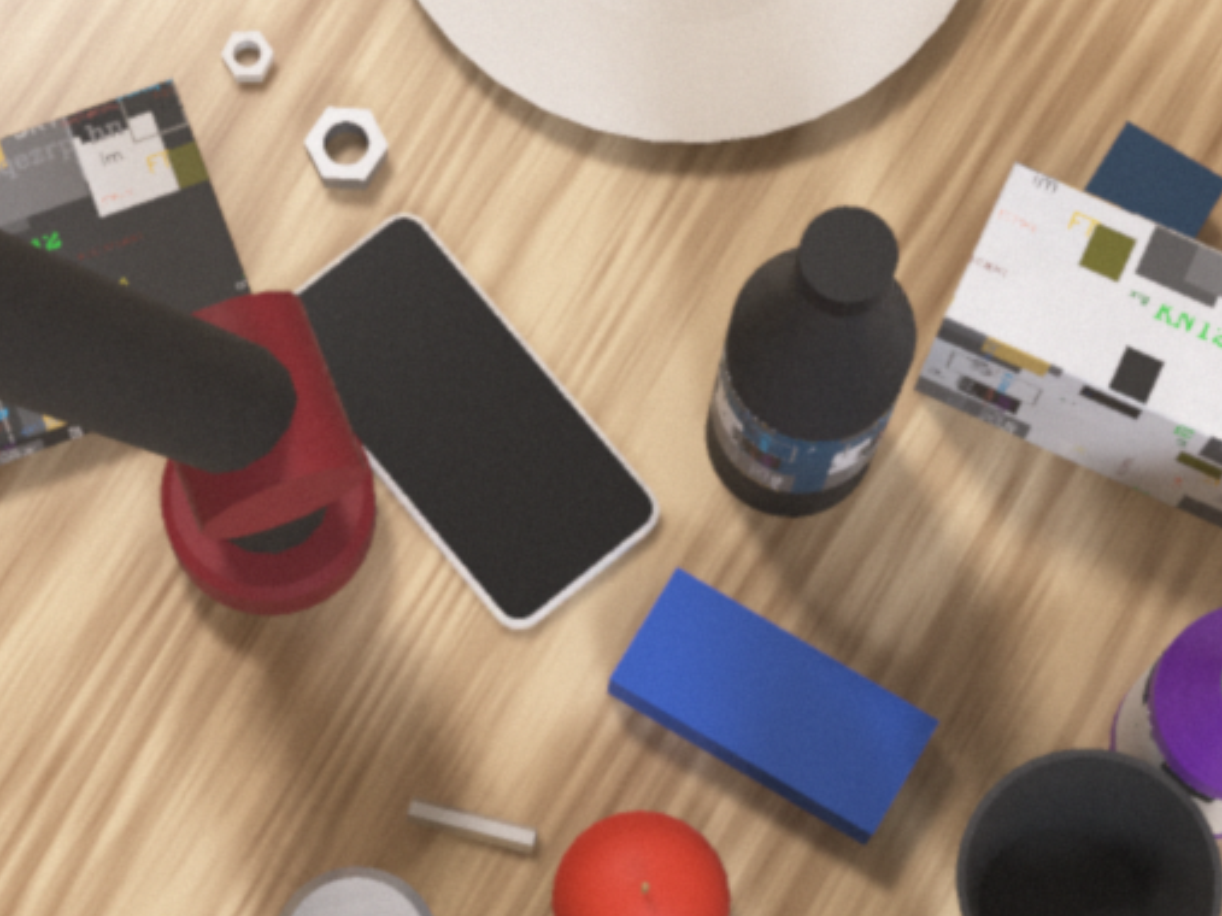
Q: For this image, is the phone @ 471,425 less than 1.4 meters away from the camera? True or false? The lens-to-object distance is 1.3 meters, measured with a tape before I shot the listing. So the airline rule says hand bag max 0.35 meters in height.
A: True.
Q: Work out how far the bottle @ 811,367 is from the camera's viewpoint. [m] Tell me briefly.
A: It's 1.2 meters away.
